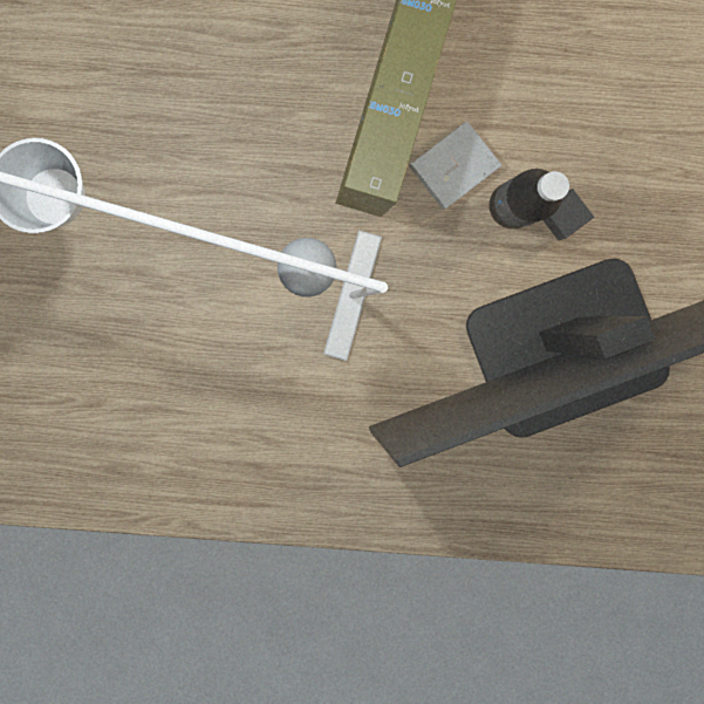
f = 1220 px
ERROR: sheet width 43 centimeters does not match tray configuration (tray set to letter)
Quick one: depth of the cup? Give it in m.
1.22 metres.
